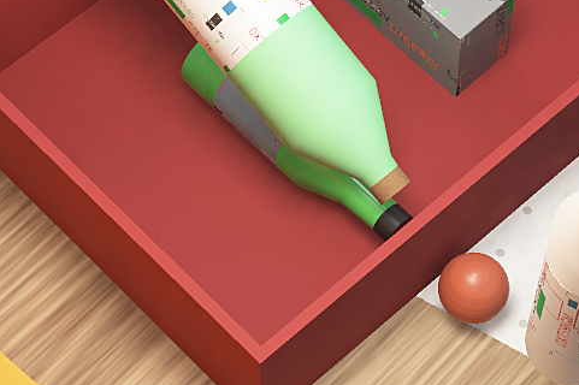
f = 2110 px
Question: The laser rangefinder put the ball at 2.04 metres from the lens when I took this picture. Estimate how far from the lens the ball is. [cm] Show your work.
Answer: Depth = 204.0 cm (given)
There's nothing to calculate: the depth is 204.0 cm.
